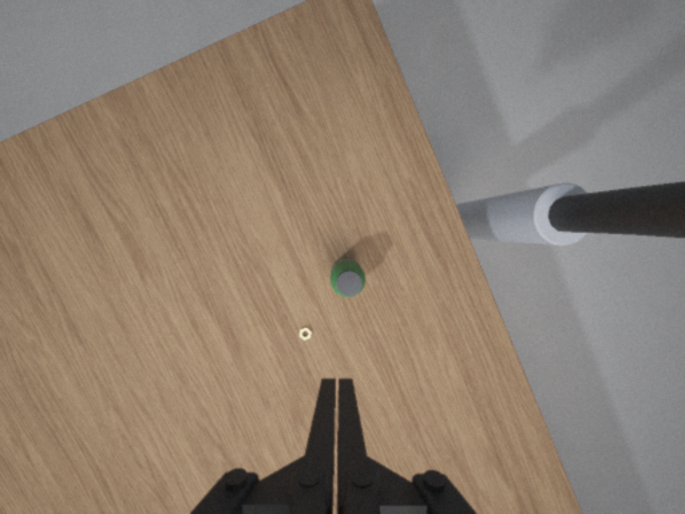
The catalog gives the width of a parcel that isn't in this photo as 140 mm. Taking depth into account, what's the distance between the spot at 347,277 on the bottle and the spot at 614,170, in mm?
1307 mm.
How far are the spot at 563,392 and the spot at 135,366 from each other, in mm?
1437 mm.
